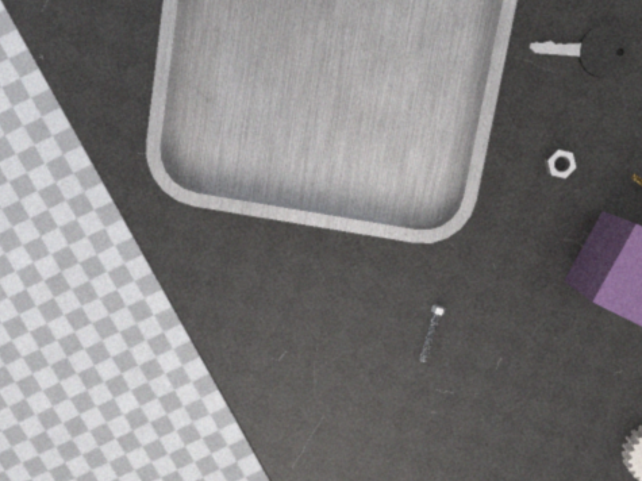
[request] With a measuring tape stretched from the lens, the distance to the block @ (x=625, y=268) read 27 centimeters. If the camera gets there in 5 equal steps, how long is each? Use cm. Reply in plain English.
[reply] That comes to 5.4 centimeters.
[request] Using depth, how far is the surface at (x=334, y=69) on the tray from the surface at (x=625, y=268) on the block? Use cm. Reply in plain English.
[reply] 14.3 centimeters
